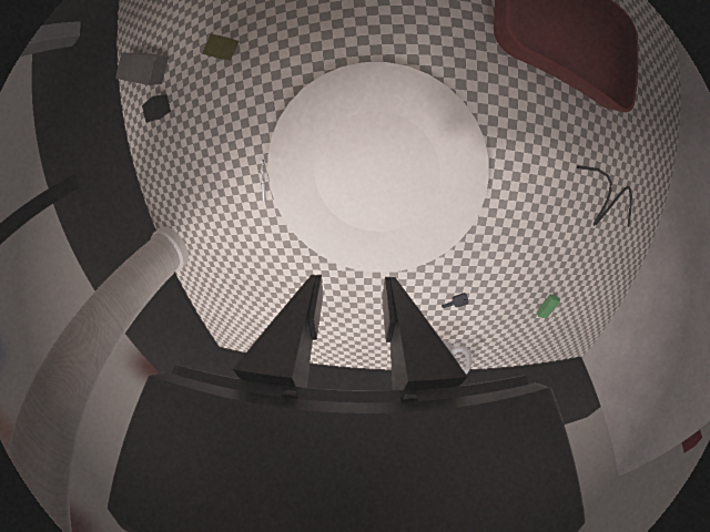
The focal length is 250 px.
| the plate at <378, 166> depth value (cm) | 25.6 |
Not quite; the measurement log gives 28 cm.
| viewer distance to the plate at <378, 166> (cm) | 28 |
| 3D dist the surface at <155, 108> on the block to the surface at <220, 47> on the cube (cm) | 14.1 |
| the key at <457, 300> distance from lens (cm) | 38.3 |
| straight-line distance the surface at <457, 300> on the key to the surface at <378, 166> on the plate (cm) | 25 |
